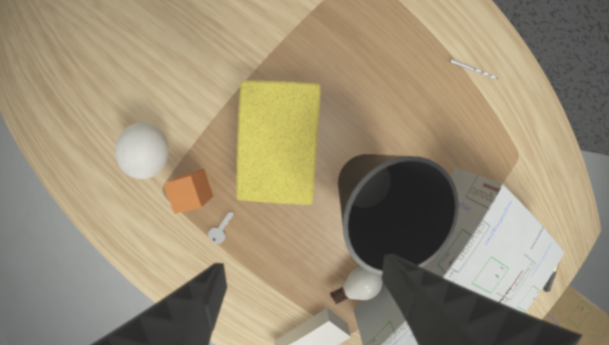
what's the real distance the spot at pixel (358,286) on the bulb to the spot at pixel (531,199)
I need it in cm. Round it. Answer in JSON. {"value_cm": 28}
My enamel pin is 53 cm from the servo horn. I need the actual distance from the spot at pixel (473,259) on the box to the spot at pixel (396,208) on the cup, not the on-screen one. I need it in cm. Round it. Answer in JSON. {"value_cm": 9}
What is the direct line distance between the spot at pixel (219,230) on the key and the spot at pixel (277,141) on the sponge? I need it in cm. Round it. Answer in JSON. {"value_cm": 12}
